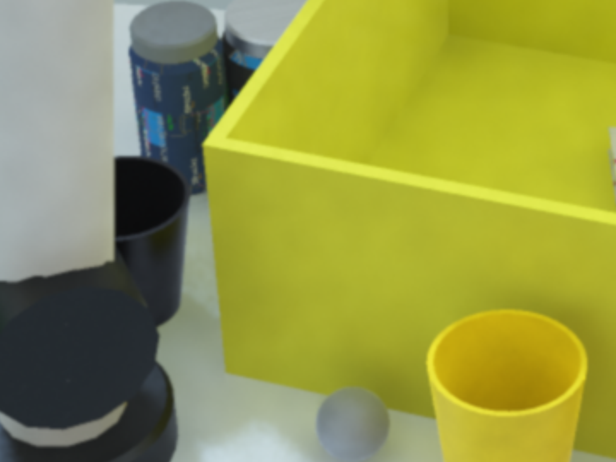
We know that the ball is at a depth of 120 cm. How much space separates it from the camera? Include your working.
Depth ≈ 120.0 cm (from the question)
There's nothing to calculate: the depth is 120.0 cm.
